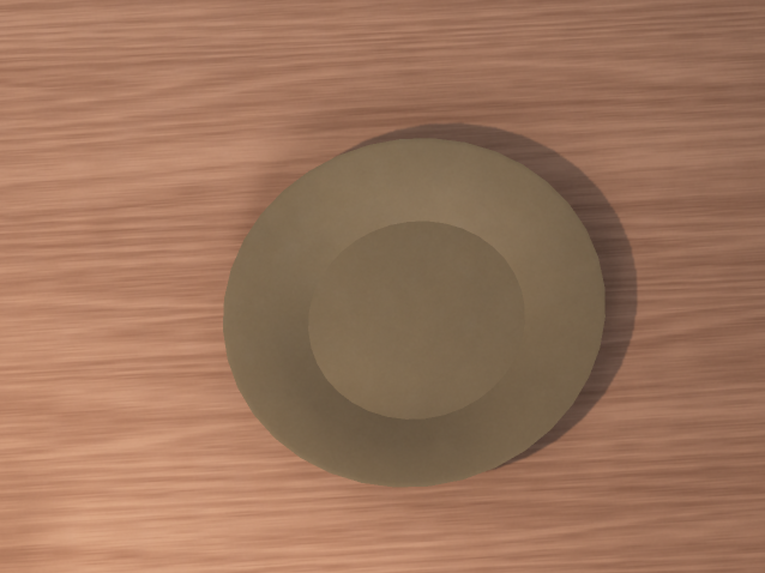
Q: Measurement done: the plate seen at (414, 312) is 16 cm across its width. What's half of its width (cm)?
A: 8
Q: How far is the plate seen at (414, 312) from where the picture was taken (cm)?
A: 130
